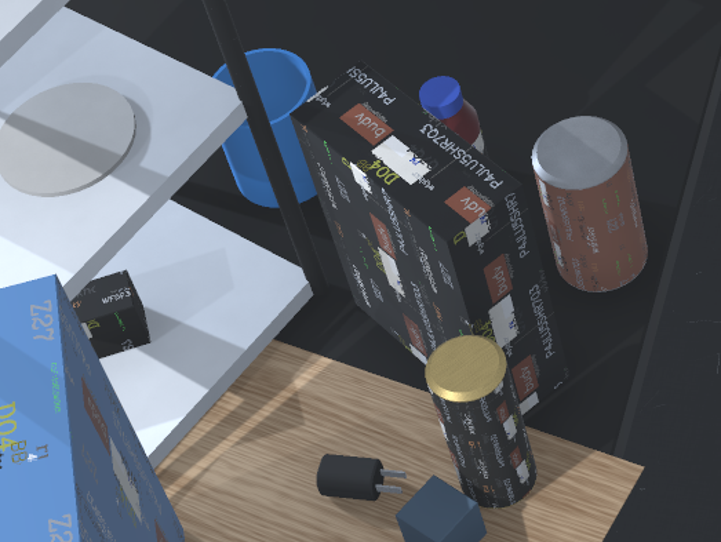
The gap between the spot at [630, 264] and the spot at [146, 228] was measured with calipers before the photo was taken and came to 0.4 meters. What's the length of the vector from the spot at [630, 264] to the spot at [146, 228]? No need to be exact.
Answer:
0.4 meters
